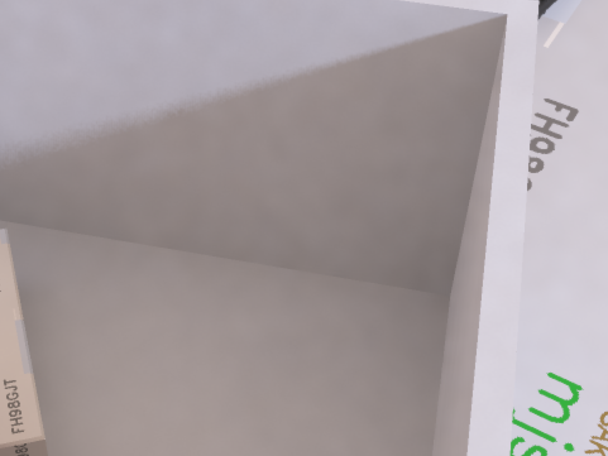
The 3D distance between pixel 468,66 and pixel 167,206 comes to 11.7 cm.
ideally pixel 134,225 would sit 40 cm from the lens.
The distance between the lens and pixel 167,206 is 42.3 cm.
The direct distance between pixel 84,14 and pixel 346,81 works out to 7.9 cm.
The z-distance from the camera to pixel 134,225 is 43.3 cm.
